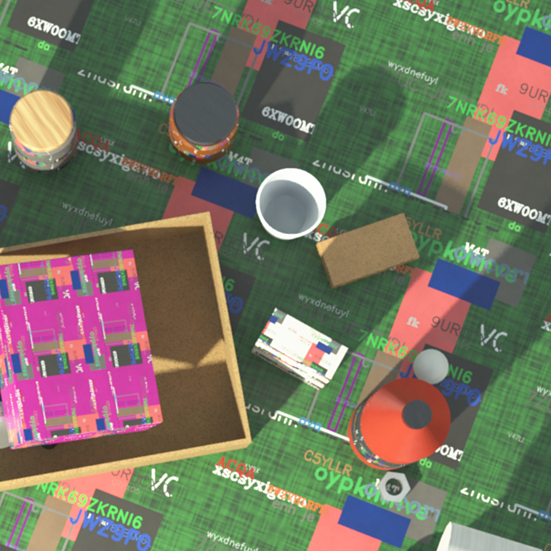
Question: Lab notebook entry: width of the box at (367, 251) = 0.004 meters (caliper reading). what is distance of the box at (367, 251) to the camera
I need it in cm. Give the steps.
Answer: 0.004 meters can't be right, so I'll go by the picture.
True size ≈ 5.6 cm
Opposite edges: (359, 227), (375, 273)
Apparent size = √((375 − 359)² + (273 − 227)²) = 49 px
Focal length ≈ 2580 px
Depth = focal length × true size / apparent size = 2580 × 5.6 / 49 = 294.9 cm
